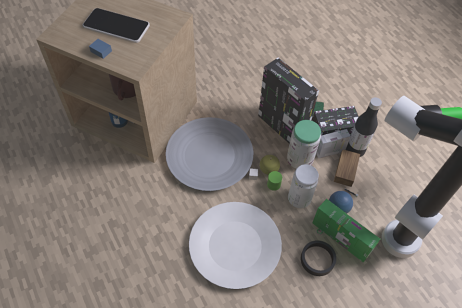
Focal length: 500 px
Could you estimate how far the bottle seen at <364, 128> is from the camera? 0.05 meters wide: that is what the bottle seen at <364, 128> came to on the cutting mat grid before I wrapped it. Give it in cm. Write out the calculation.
Actual size: about 5.0 cm (your figure)
Edge pixels: (356, 122), (375, 130)
Apparent size = sqrt((375 - 356)^2 + (130 - 122)^2) = 21 px
Distance = focal length * actual size / apparent size = 500 * 5.0 / 21 = 119.0 cm
